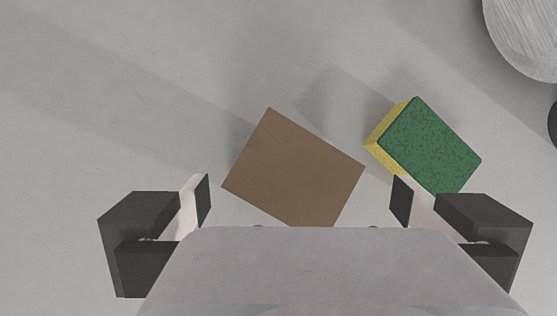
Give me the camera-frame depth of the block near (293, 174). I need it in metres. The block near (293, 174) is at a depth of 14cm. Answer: 0.14 m
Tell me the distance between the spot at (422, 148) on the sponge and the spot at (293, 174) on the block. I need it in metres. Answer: approximately 0.124 m
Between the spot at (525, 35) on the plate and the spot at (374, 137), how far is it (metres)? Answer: approximately 0.194 m
